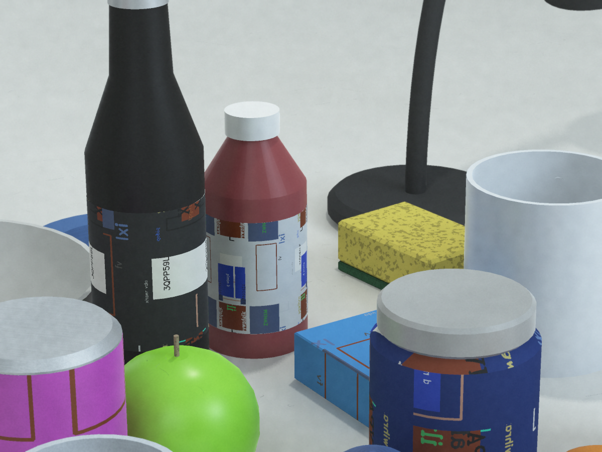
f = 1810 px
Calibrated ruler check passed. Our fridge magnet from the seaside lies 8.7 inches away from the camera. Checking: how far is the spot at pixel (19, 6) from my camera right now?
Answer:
68.6 inches
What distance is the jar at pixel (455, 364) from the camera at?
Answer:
31.6 inches
